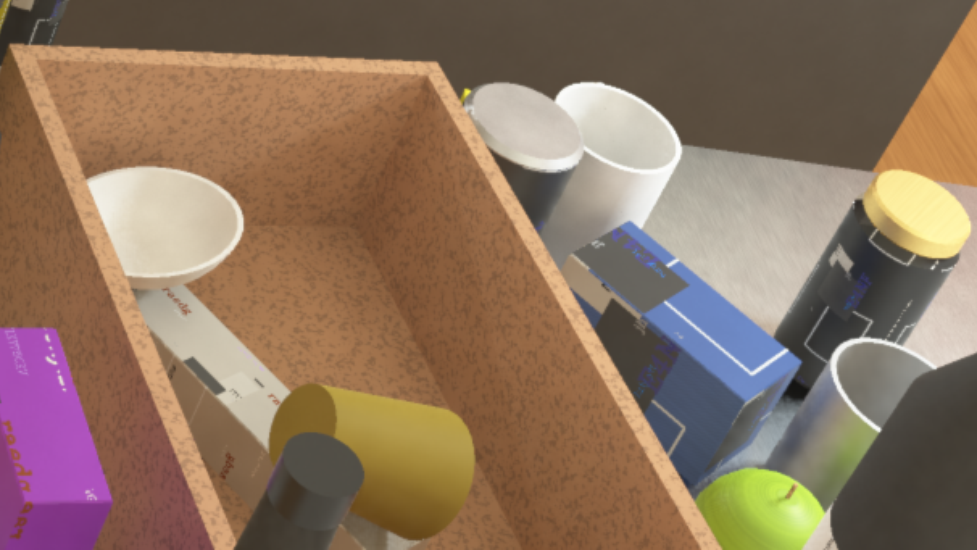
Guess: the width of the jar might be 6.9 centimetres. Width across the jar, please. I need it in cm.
6.6
